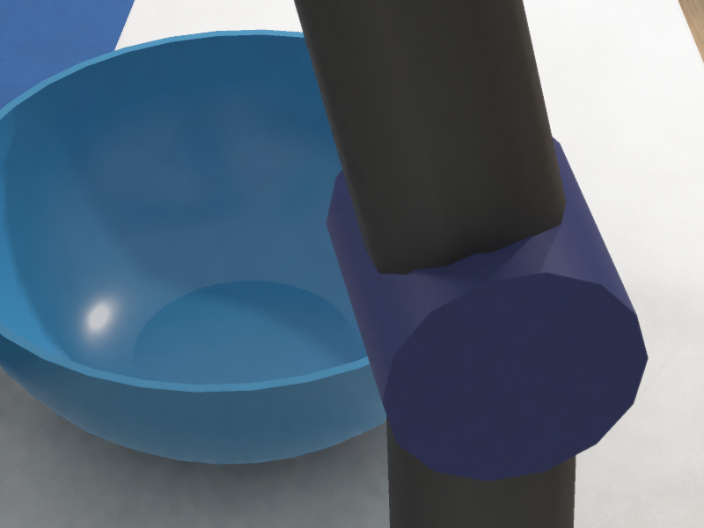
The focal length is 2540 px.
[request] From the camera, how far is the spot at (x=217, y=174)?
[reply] The depth is 83.2 centimetres.
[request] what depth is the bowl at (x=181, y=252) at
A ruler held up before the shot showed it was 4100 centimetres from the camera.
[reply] It looks closer to 82.6 centimetres, so I'd double-check that 4100 centimetres.
